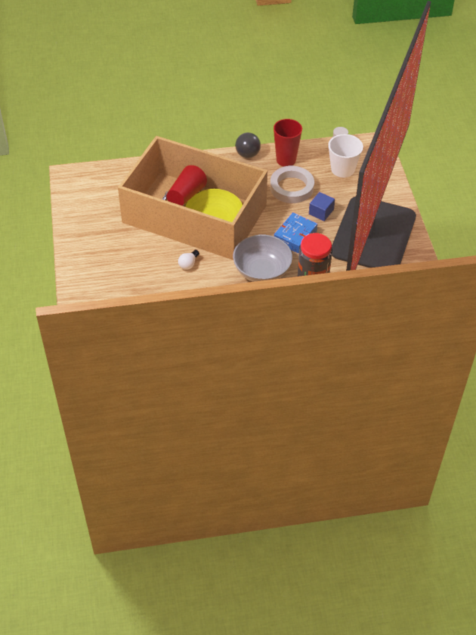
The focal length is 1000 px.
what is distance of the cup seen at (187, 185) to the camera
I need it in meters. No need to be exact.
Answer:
2.4
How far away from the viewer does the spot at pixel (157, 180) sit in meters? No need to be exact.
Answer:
2.5
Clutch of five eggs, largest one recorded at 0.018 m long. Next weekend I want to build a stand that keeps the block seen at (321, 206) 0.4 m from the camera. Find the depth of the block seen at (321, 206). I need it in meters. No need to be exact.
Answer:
2.4
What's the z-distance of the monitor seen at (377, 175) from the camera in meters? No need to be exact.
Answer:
2.1
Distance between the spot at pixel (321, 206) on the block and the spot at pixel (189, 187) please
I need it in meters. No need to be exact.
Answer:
0.3
